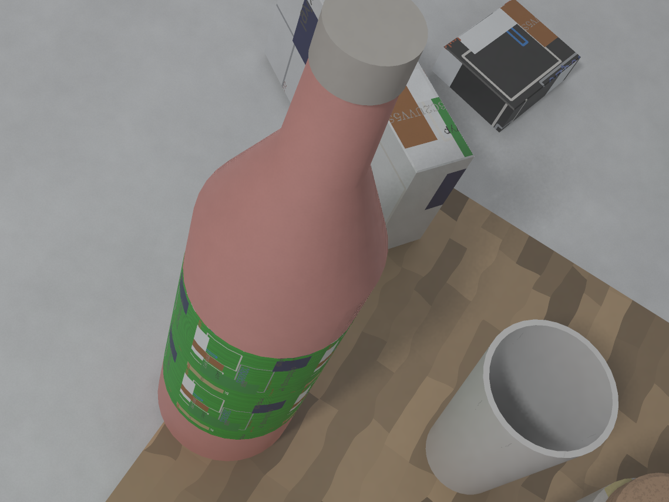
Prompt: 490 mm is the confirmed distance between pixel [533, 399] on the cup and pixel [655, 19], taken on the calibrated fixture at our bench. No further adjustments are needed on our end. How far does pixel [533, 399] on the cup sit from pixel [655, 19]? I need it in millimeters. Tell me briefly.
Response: 490 mm

